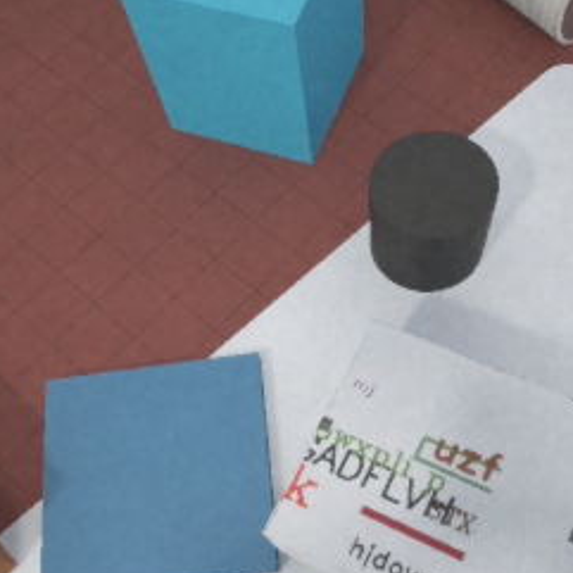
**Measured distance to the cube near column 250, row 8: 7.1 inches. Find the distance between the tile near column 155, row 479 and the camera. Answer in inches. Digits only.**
6.5

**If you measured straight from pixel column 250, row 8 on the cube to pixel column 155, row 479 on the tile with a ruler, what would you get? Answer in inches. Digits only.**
4.7

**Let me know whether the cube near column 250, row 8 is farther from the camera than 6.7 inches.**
Yes

